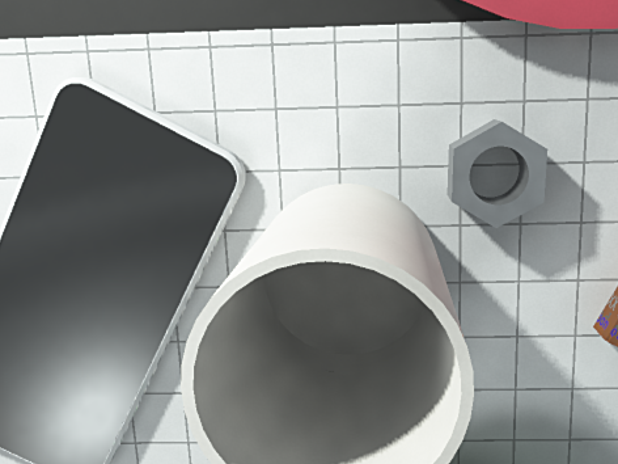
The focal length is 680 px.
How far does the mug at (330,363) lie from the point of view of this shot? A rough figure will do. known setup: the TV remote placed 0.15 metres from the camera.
0.26 metres
